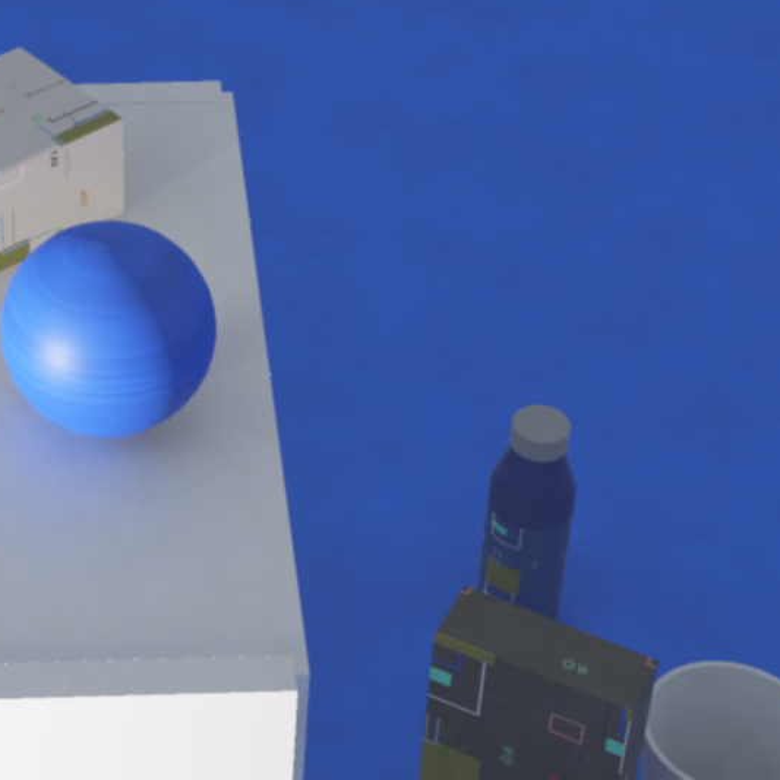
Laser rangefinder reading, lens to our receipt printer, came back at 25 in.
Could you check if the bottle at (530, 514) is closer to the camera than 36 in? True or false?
False

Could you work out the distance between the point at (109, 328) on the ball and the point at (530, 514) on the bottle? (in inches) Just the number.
27

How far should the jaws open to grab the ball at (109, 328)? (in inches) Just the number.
2

